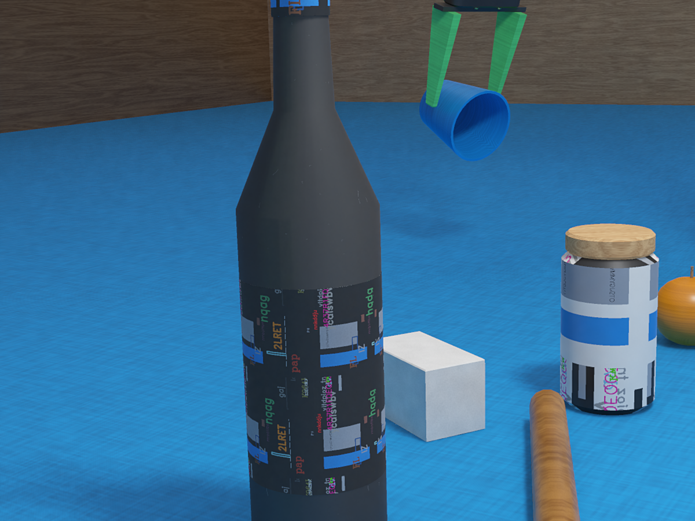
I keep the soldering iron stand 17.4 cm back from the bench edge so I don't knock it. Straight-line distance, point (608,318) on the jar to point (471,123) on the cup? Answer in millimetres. 613 mm
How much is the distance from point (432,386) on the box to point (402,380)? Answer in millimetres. 31 mm
